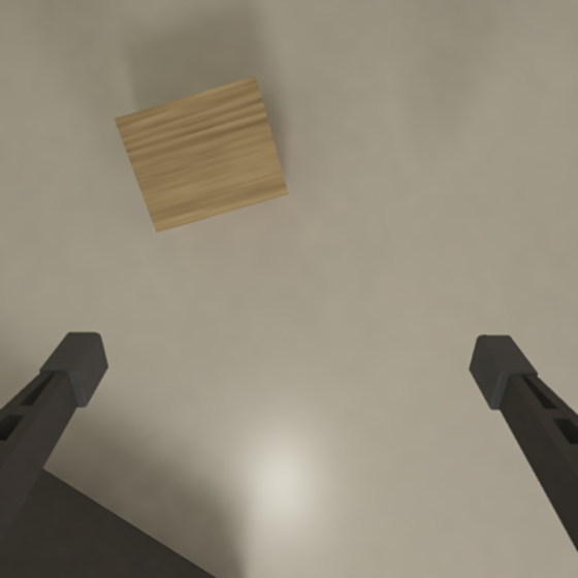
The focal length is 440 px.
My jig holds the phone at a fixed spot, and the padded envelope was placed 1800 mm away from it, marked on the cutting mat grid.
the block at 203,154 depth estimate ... 140 mm.
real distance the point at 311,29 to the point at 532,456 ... 149 mm.
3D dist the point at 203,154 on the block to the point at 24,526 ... 159 mm.
